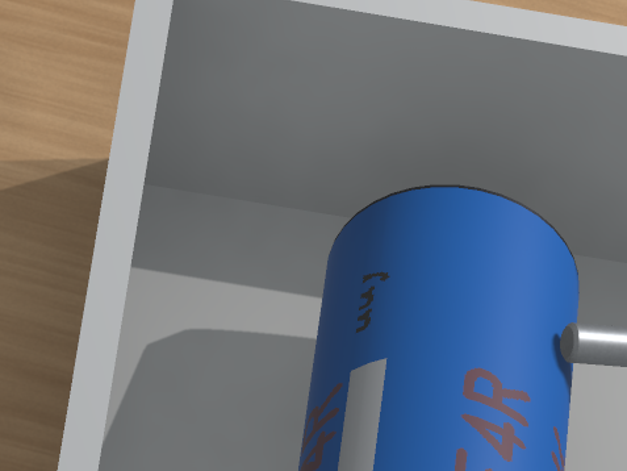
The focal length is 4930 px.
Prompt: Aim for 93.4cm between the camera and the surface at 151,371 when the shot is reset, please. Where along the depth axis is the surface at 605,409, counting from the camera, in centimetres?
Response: roughly 105cm

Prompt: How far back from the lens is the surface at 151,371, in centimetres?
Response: roughly 104.1cm

